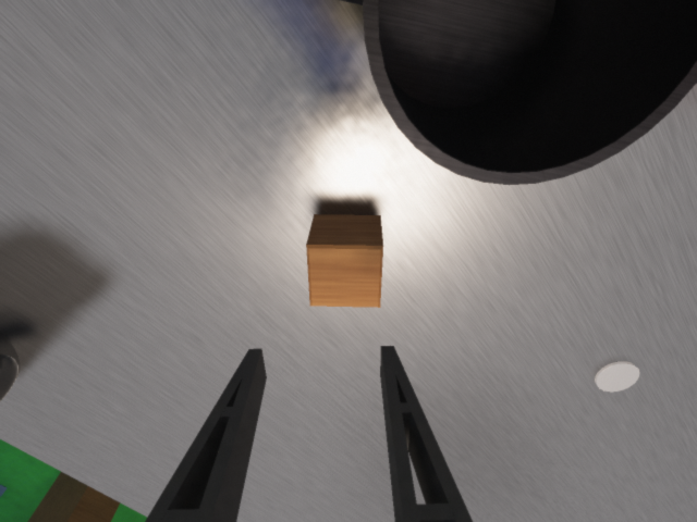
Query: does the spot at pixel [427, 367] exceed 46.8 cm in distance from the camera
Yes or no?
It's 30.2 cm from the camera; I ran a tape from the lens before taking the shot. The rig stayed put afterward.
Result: no
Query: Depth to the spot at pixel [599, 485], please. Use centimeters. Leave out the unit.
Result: 37.4
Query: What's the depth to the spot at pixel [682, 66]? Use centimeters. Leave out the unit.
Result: 10.3
